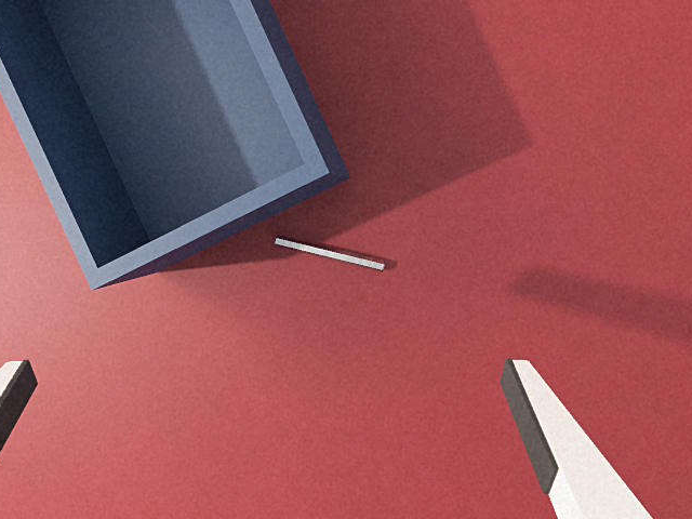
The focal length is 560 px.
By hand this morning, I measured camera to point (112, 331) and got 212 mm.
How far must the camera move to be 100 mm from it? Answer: 112 mm
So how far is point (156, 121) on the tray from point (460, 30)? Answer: roughly 109 mm
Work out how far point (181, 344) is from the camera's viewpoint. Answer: roughly 208 mm
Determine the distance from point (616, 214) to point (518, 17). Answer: roughly 69 mm
